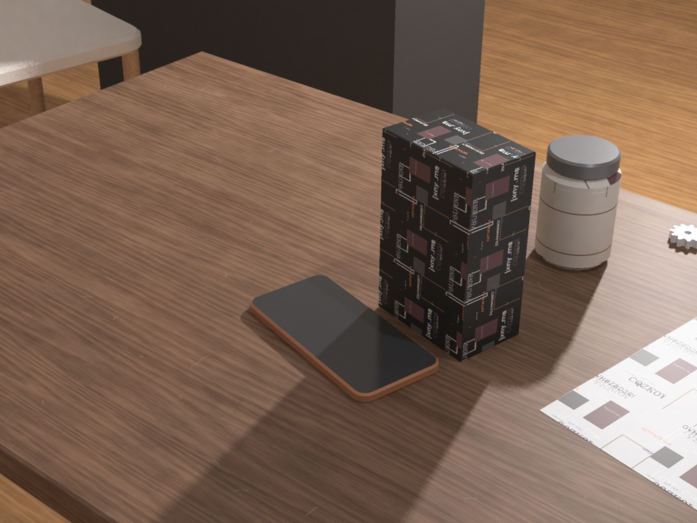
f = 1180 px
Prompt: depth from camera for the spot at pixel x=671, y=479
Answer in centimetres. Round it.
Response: approx. 78 cm

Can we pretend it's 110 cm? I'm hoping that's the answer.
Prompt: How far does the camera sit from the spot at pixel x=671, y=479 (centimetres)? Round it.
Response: approx. 78 cm

